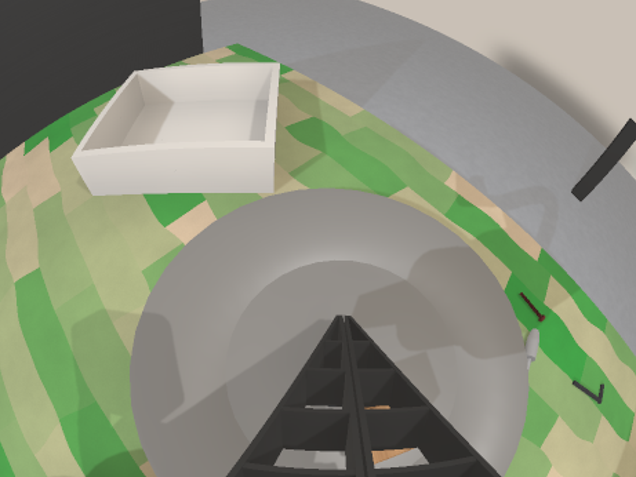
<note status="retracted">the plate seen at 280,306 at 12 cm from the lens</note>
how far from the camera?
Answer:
approximately 15 cm
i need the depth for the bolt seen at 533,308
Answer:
approximately 17 cm
